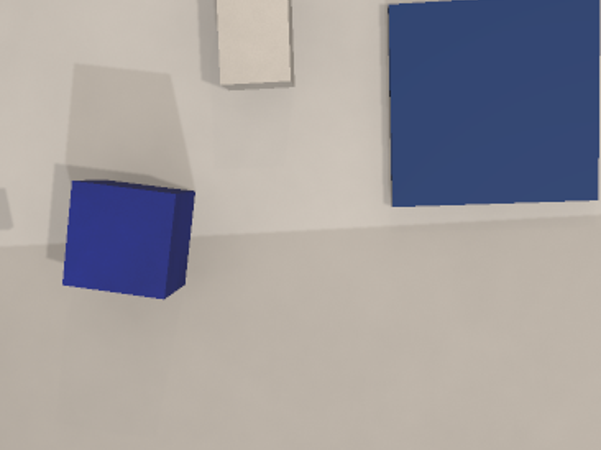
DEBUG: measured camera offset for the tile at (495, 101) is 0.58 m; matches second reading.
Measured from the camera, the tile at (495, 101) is 0.58 m away.
